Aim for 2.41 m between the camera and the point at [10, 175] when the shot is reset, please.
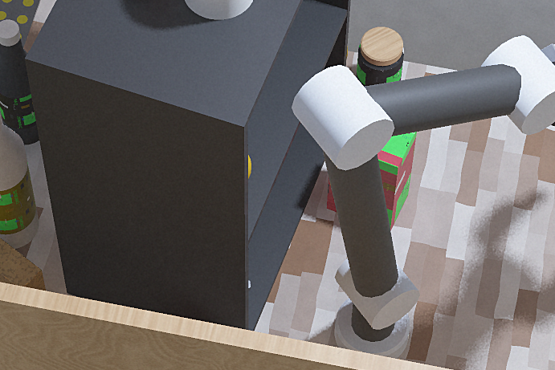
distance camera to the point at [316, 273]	2.5 m
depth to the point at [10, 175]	2.36 m
